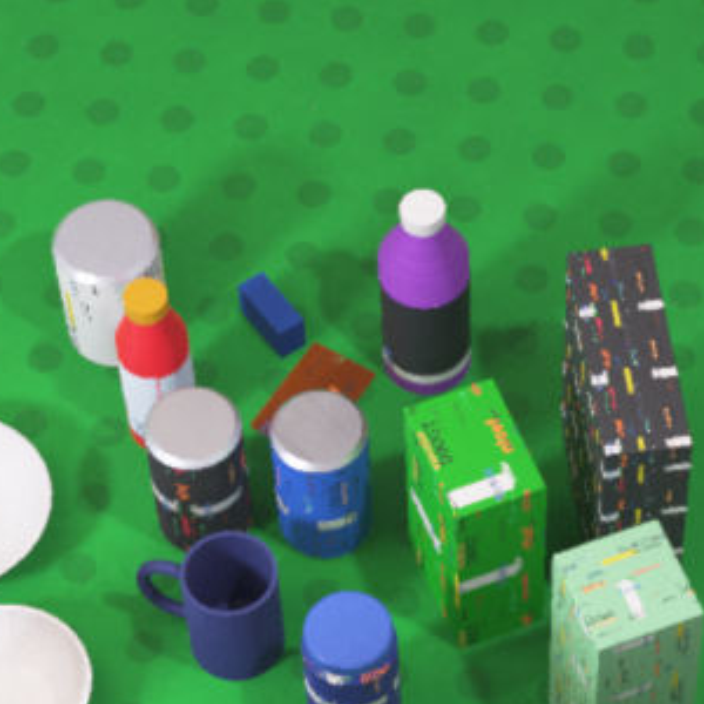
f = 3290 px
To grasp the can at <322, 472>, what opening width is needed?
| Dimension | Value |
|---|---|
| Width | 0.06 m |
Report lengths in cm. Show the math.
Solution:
True size = 6.0 cm (given)
There's nothing to calculate: the width is 6.0 cm.
